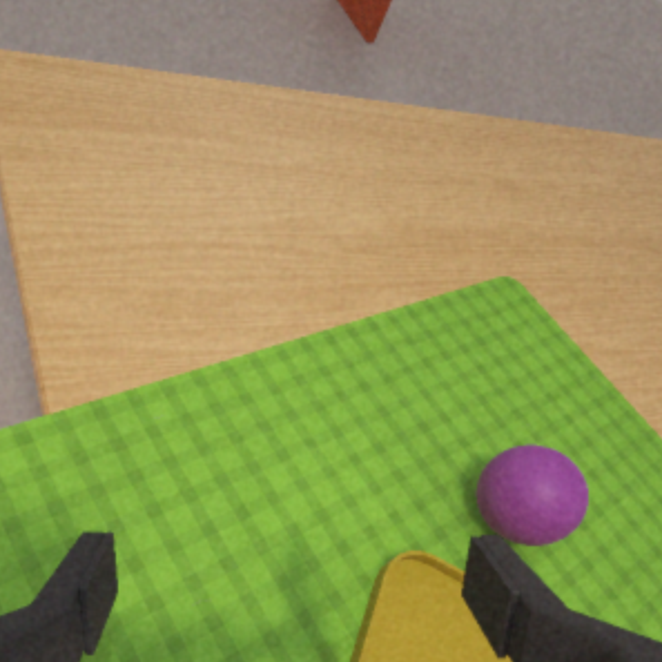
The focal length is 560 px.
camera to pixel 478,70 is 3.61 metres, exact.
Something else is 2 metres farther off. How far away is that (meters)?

5.61 metres.

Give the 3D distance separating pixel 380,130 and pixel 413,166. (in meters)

Around 0.07 metres.

